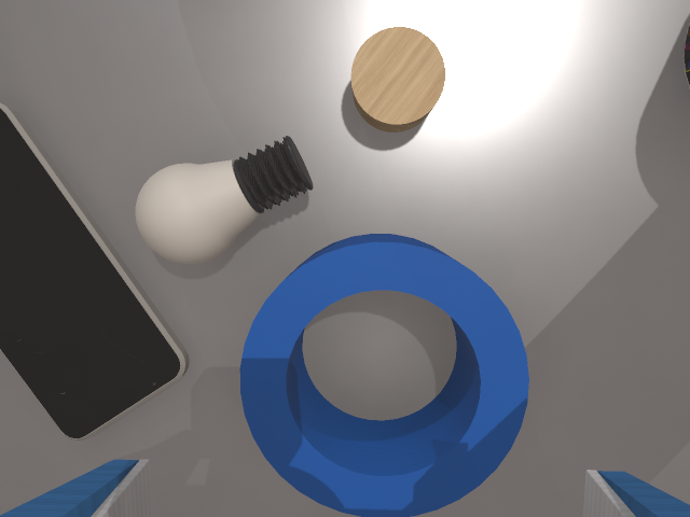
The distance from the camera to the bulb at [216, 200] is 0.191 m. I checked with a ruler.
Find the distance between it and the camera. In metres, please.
It's 0.191 m away.
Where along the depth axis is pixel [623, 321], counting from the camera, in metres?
0.228 m.
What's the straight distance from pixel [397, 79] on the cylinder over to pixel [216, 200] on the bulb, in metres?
0.092 m
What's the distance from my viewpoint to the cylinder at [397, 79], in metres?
0.197 m.
